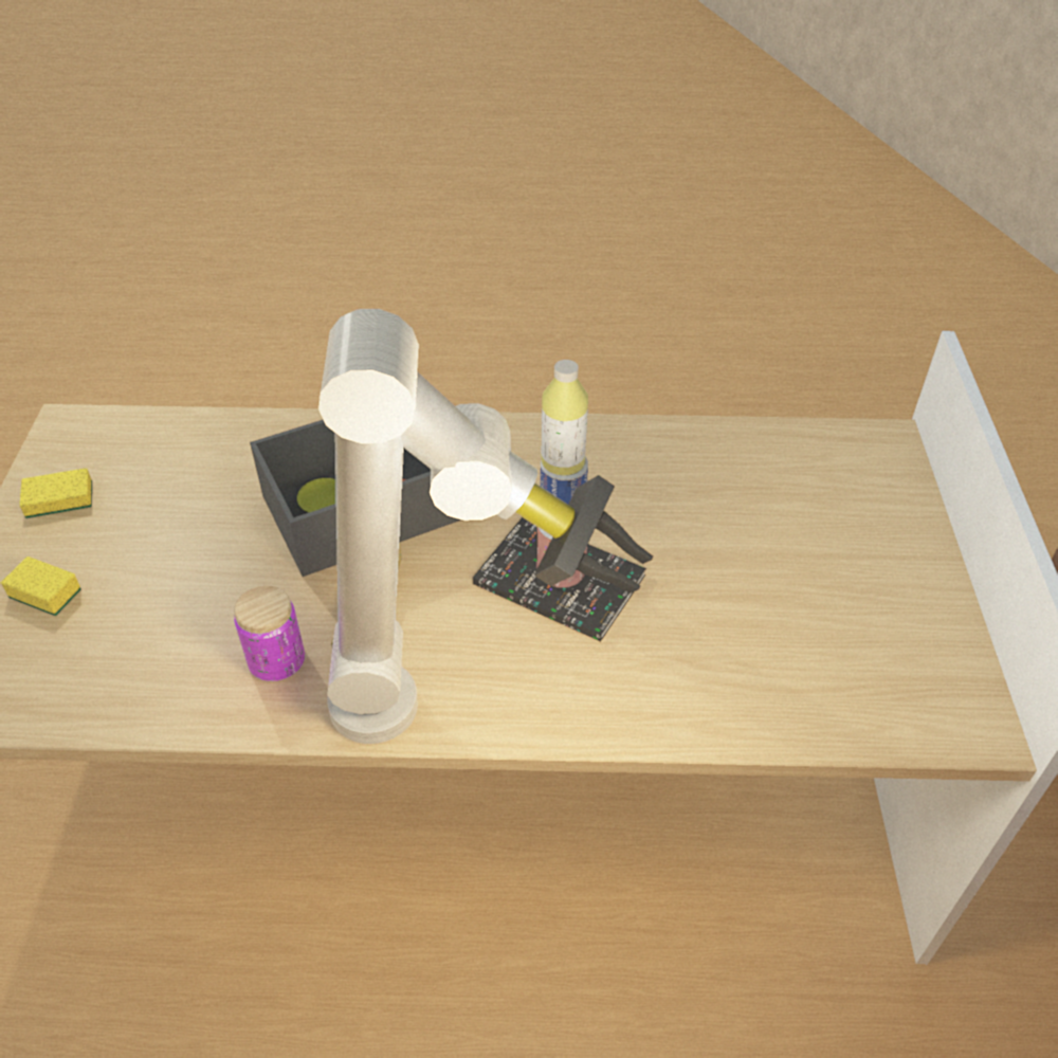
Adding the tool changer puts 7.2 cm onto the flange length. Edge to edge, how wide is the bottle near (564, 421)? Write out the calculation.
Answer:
Depth ≈ 139.3 cm
Edge pixels: (542, 417), (586, 417)
Span in the image = 586 - 542 = 44 px
Focal length ≈ 1070 px
Physical span = depth · span in the image / focal length = 139.3 · 44 / 1070 = 5.7 cm
